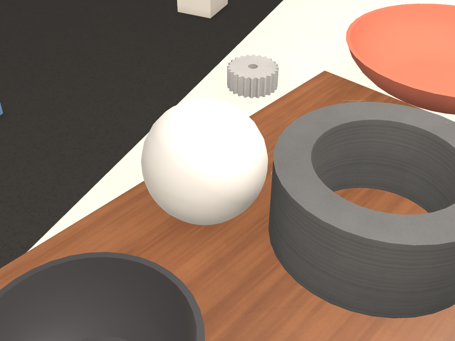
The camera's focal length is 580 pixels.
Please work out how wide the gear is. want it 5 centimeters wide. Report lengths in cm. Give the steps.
Distance from the camera ≈ 42.2 cm
Edge pixels: (227, 76), (278, 76)
Apparent span = 278 − 227 = 51 px
Physical span = distance from the camera × apparent span / focal length = 42.2 × 51 / 580 = 3.7 cm
